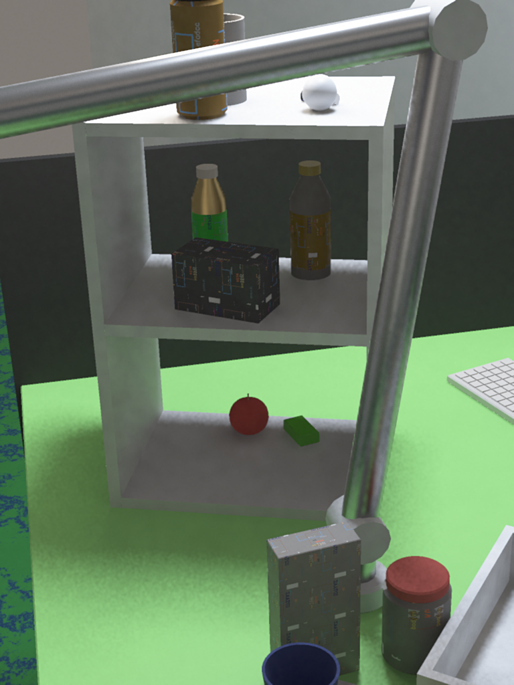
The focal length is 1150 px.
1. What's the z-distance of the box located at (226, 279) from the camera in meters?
1.48
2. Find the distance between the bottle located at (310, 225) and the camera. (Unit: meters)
1.58
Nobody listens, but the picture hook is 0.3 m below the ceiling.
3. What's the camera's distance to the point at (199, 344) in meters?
2.01
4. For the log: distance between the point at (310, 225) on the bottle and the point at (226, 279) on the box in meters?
0.17
